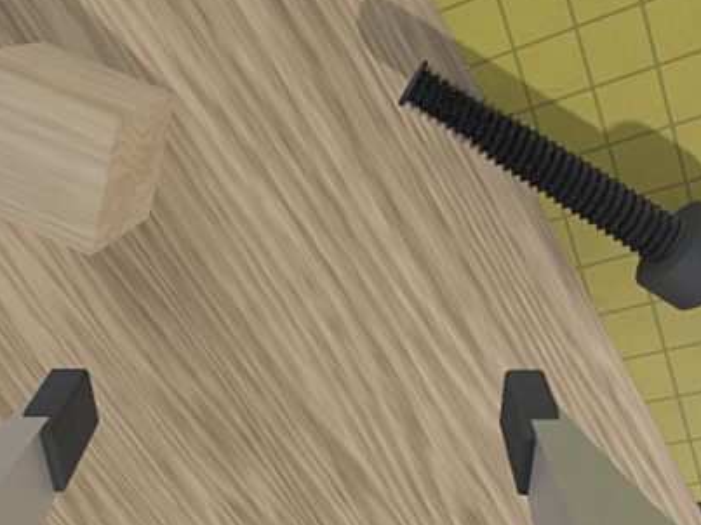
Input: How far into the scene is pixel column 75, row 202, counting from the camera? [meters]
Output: 0.172
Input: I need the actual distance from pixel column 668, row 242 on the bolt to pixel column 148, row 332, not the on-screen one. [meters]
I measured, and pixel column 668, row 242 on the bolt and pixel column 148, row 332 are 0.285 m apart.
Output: 0.285
